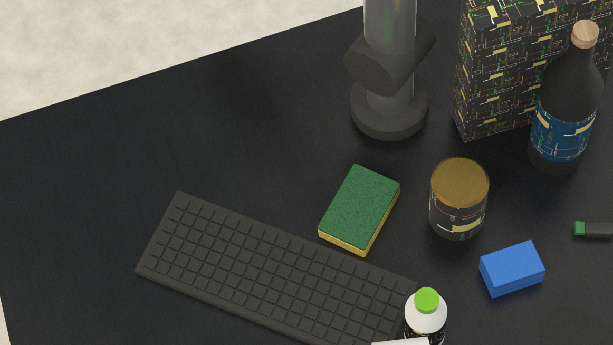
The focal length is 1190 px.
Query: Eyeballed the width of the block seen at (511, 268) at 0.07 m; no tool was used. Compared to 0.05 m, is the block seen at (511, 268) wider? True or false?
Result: True.
